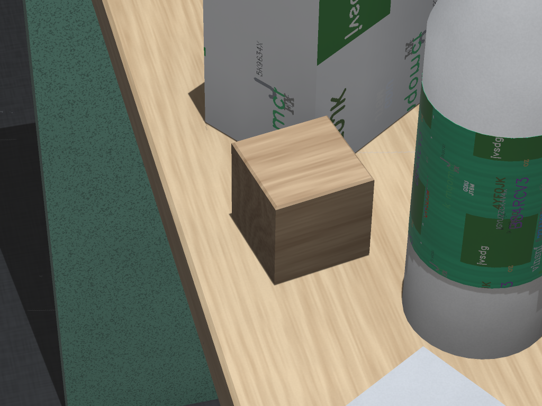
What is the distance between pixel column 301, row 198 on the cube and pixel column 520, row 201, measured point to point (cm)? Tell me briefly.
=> Somewhere around 9.8 centimetres.
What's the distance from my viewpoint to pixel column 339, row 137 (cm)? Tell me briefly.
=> 71.8 centimetres, roughly.
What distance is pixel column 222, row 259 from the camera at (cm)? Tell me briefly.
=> 72.7 centimetres or so.
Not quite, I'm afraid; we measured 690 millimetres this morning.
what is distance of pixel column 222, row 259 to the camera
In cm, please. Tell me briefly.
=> That's 69 centimetres.
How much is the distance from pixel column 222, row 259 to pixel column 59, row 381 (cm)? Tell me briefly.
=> Straight line: 79.2 centimetres.
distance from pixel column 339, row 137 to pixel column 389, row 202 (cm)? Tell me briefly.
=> It comes to 4.7 centimetres.
